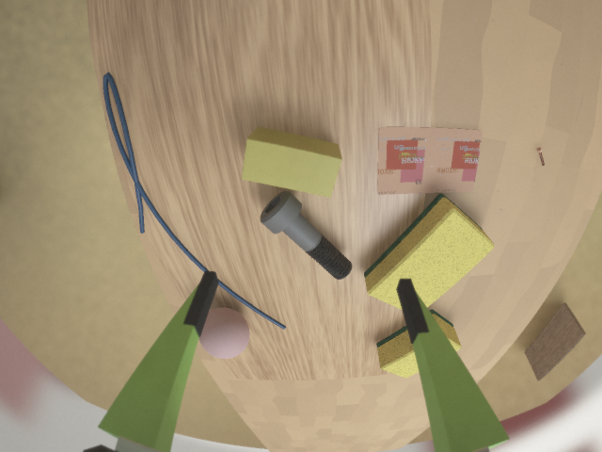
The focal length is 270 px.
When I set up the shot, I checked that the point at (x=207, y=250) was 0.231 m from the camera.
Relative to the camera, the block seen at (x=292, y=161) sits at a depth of 0.151 m.
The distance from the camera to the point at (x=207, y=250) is 0.231 m.
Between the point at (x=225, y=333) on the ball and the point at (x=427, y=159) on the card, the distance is 0.223 m.
